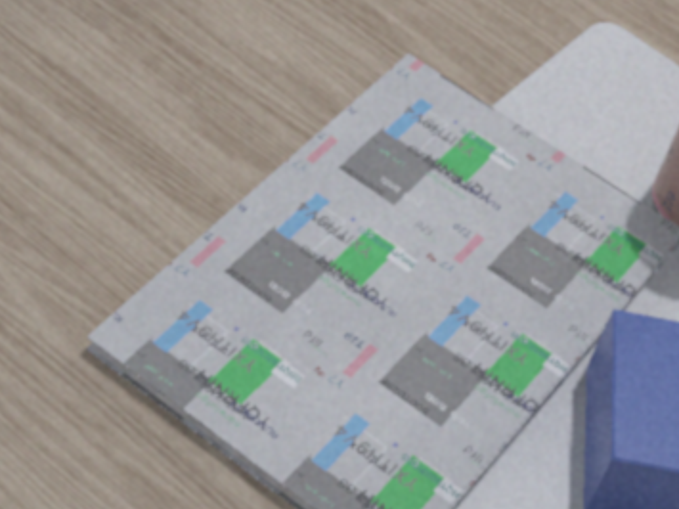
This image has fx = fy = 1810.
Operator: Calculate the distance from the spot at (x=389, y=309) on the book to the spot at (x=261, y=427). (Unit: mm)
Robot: Around 90 millimetres, point to point.
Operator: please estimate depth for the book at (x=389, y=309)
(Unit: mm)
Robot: I'd estimate 823 millimetres.
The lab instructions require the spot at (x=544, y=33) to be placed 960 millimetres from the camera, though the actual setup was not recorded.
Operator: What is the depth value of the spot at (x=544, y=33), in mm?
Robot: 969 millimetres or so.
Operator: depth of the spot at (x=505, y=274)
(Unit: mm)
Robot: Around 847 millimetres.
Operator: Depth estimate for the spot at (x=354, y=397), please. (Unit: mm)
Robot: 790 millimetres.
